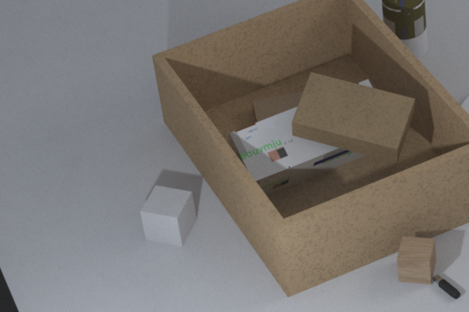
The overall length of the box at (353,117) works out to 0.15 meters.
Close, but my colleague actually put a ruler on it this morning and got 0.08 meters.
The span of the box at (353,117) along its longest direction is 0.08 meters.
